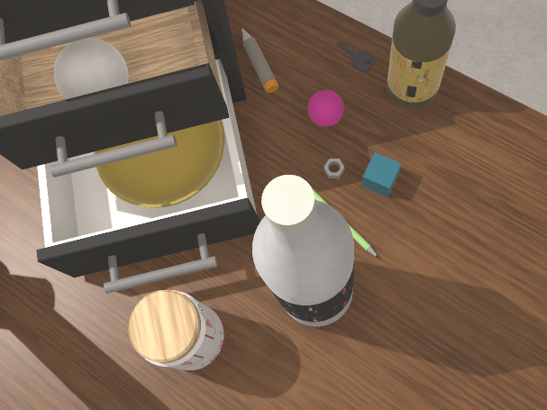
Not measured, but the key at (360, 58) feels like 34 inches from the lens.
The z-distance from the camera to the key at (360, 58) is 27.5 inches.
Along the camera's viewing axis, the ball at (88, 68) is 21.3 inches out.
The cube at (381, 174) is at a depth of 24.6 inches.
